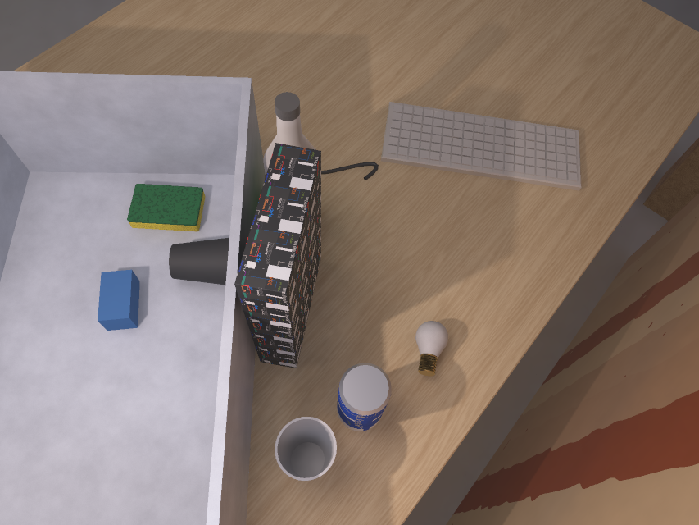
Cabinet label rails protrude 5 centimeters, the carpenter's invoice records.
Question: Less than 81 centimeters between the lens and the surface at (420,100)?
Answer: No.

